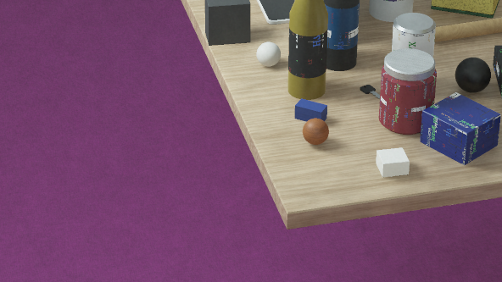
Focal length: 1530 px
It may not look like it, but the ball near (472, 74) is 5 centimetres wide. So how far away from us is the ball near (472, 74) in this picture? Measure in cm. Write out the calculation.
Physical size: about 5.0 cm (given)
Edge pixels: (455, 74), (490, 74)
Size in the image = 490 - 455 = 35 px
Depth = focal length * physical size / size in the image = 1530 * 5.0 / 35 = 218.6 cm
